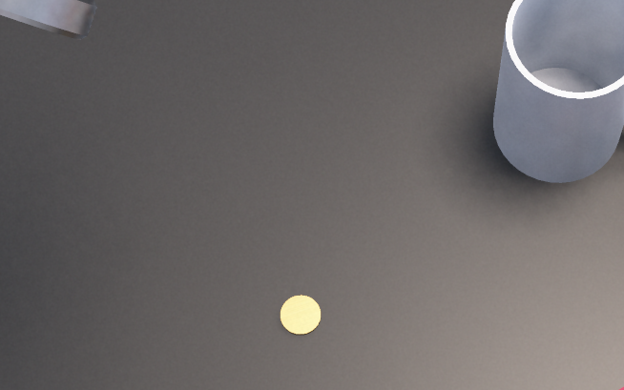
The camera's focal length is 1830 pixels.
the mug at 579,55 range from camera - 93.2 cm
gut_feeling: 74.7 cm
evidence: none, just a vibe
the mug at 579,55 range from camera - 93.2 cm
